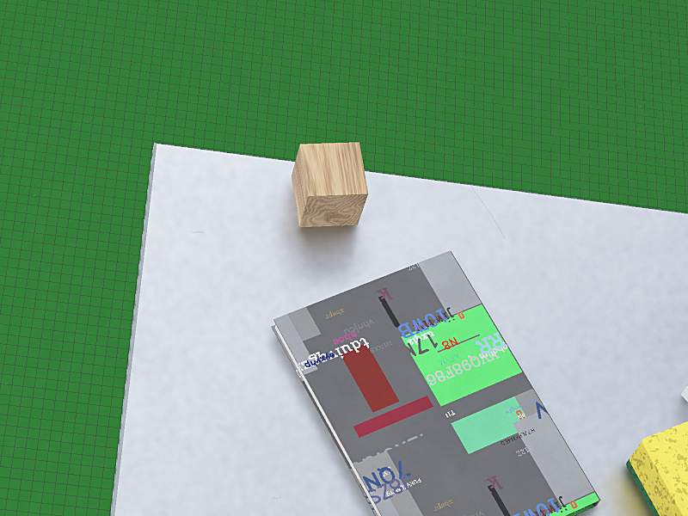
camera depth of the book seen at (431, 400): 1.25 m
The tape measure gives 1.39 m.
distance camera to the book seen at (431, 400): 1.39 m
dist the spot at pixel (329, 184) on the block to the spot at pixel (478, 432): 0.21 m
